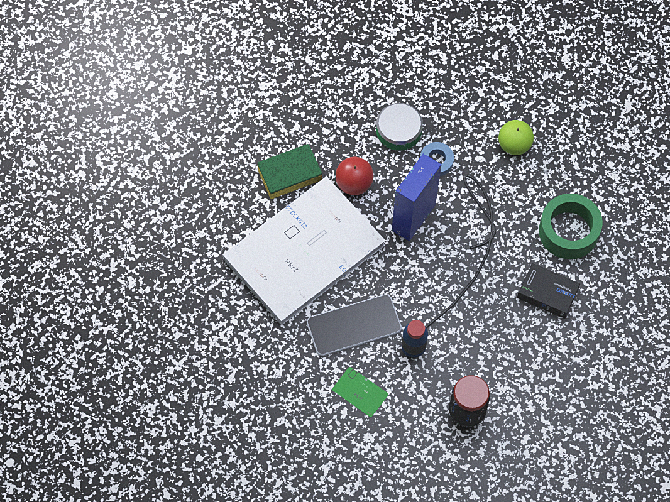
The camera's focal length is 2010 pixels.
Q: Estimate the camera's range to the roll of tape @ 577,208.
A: 3.61 meters.
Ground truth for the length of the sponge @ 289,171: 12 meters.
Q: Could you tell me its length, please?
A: It looks closer to 0.1 meters, so I'd double-check that 12 meters.
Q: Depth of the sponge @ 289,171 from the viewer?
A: 3.65 meters.
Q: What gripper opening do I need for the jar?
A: 0.06 meters.
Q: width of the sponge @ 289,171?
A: 0.07 meters.
